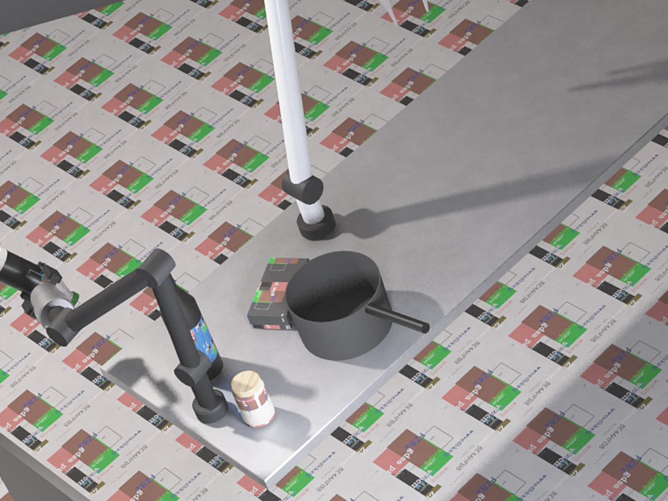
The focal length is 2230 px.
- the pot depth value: 4.59 m.
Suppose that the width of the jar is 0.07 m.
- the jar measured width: 0.07 m.
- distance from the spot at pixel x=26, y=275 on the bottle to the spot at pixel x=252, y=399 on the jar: 0.58 m.
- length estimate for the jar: 0.13 m.
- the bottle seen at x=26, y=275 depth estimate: 4.9 m.
